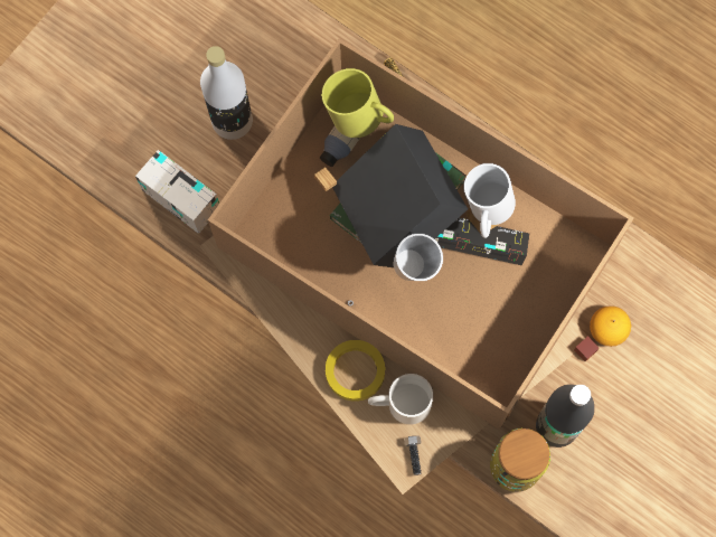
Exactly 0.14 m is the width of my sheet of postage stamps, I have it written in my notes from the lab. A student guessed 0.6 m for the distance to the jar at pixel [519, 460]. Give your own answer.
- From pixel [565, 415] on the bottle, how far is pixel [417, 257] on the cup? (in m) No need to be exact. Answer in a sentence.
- The direct distance between pixel [565, 415] on the bottle and pixel [417, 257] on the cup works out to 0.4 m.
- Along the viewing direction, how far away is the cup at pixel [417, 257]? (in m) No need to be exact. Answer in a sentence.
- The distance from the camera to the cup at pixel [417, 257] is 2.5 m.
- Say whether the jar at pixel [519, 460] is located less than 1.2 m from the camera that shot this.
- nope
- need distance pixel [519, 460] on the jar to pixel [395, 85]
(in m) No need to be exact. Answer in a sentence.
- Pixel [519, 460] on the jar and pixel [395, 85] are 0.7 m apart.
